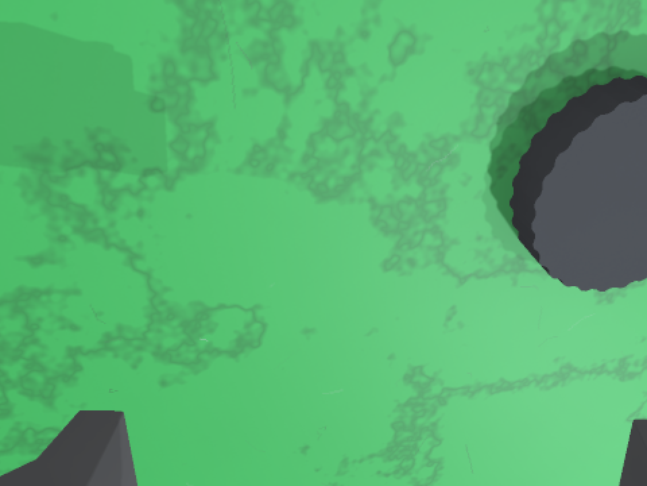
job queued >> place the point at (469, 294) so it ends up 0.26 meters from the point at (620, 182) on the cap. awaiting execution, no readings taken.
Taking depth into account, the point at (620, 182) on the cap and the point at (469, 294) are 0.053 meters apart.
